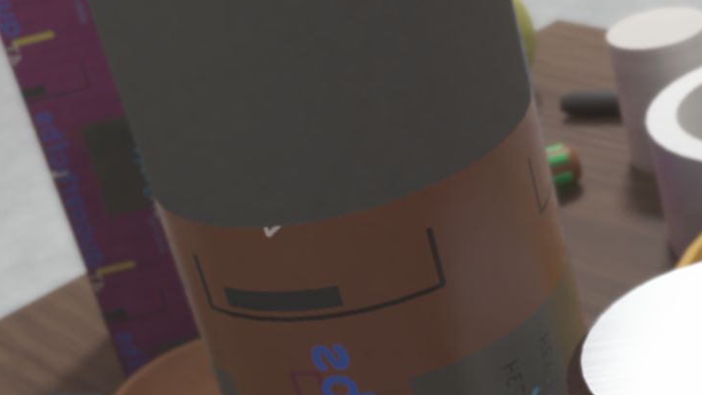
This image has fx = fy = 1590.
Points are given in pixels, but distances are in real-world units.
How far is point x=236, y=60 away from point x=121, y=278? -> 282 millimetres
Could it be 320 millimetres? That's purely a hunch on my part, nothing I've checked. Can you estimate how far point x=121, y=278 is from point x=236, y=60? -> 282 millimetres
